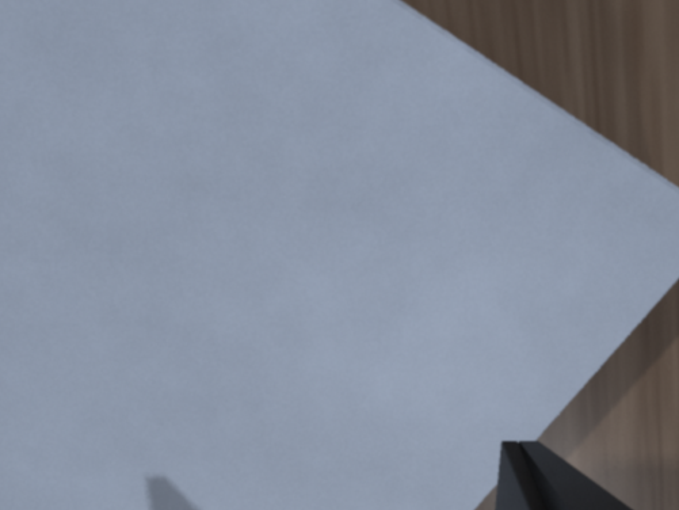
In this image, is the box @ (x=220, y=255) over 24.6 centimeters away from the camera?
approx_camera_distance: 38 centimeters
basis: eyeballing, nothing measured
No
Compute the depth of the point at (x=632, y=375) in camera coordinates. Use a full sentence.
Relative to the camera, the point at (x=632, y=375) sits at a depth of 21.6 centimeters.
